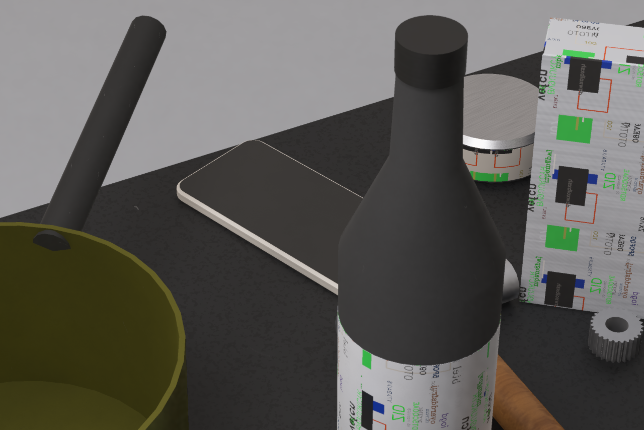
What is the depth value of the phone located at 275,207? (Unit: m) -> It's 1.077 m away.
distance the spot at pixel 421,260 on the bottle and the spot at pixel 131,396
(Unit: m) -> That's roughly 0.267 m.
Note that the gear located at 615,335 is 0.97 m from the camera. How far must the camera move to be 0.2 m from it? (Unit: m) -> Going by the figure you gave, it's 0.77 m.
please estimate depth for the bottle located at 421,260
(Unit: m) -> Depth: 0.73 m.
